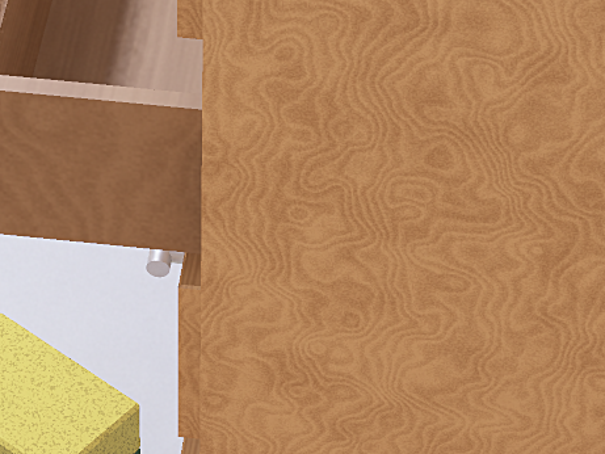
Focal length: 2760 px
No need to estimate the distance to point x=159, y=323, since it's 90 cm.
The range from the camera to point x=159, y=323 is 90 cm.
